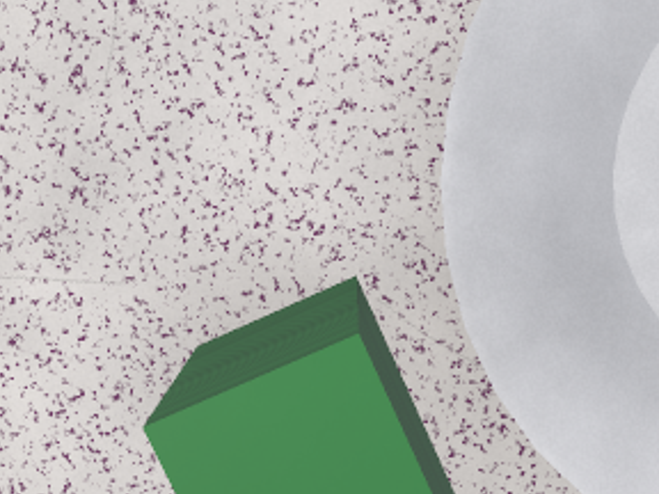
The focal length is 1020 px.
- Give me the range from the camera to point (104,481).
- About 26.3 cm
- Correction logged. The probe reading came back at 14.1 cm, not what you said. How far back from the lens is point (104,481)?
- 14.1 cm
